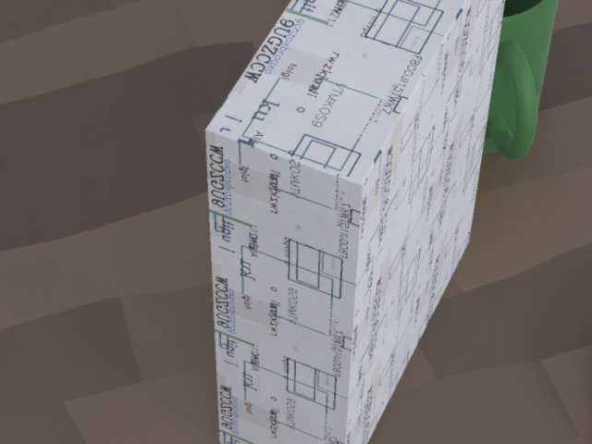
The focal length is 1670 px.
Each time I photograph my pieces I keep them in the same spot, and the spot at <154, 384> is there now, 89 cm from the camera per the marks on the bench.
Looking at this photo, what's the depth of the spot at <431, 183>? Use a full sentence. Seen from the camera, the spot at <431, 183> lies at a depth of 79 cm.
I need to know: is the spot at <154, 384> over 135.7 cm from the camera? nope
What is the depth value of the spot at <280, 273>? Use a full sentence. The distance from the camera to the spot at <280, 273> is 72.9 cm.
